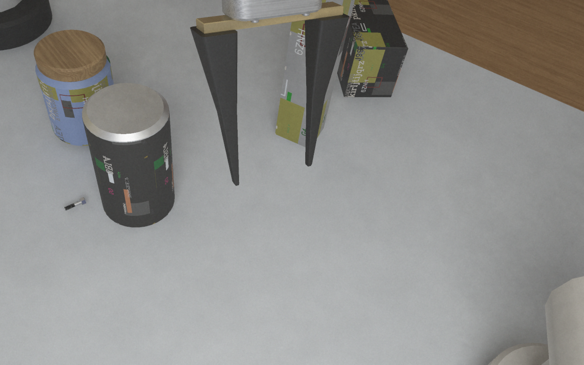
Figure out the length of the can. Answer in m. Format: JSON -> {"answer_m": 0.131}
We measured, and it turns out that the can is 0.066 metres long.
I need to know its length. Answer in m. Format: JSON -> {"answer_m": 0.066}
